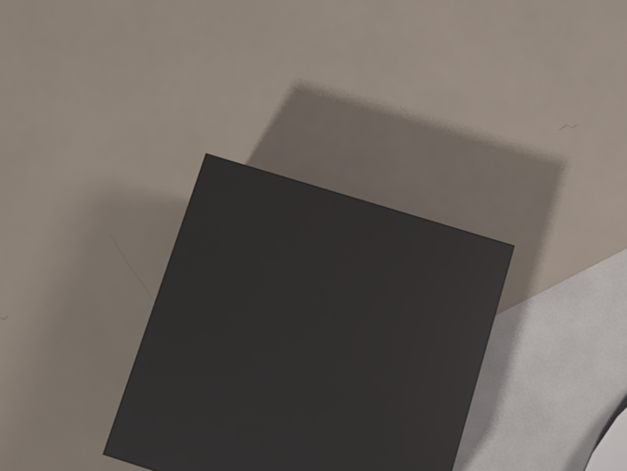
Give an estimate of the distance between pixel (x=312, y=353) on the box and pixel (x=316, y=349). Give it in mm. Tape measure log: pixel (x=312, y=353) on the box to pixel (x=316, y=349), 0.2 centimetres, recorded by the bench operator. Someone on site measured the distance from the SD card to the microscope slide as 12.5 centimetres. 2 millimeters
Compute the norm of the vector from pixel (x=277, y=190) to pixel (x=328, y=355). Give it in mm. 66 millimeters
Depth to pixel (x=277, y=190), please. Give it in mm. 433 millimeters
